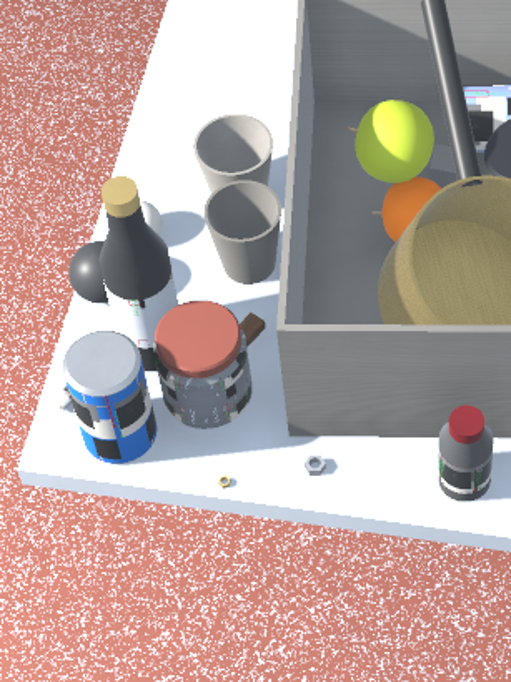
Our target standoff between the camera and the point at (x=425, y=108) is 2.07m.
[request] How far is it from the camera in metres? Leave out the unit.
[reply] 1.83
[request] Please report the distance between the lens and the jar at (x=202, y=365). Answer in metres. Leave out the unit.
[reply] 1.56
